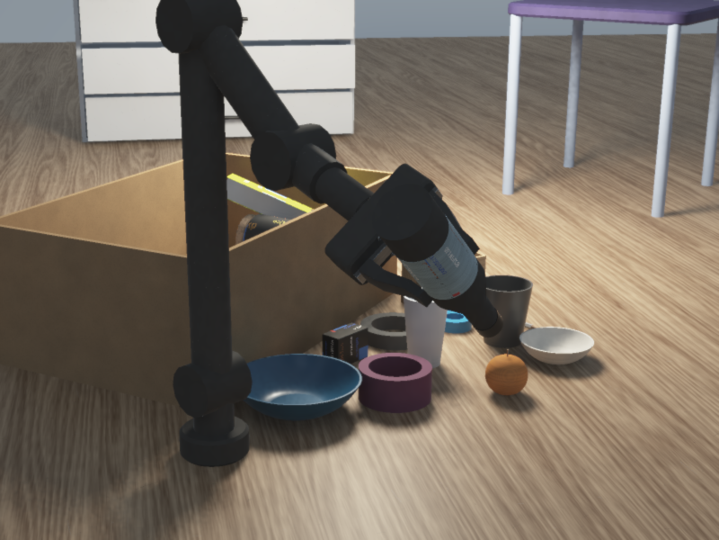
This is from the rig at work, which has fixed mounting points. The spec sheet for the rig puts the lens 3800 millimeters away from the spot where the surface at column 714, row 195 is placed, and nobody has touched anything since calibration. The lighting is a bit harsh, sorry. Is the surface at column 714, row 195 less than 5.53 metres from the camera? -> yes
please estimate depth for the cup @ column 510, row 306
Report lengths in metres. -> roughly 2.41 metres
